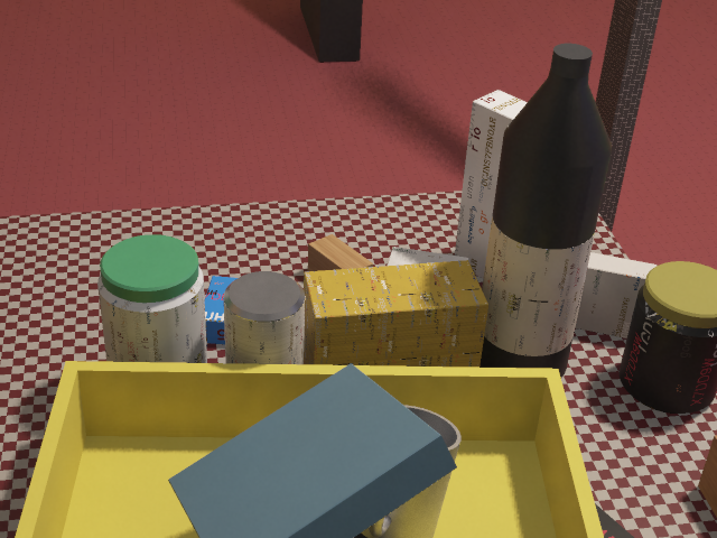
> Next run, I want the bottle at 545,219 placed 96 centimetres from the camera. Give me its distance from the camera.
88.2 centimetres
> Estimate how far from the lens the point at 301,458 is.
73.2 centimetres
